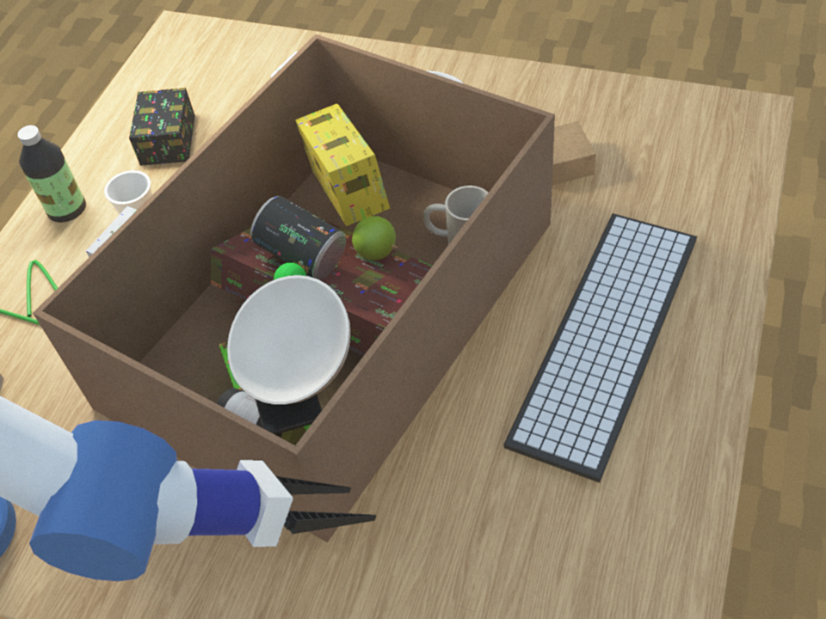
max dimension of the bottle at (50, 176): 0.17 m
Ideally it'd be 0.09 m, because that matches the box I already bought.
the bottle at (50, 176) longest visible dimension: 0.17 m
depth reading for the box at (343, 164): 1.35 m
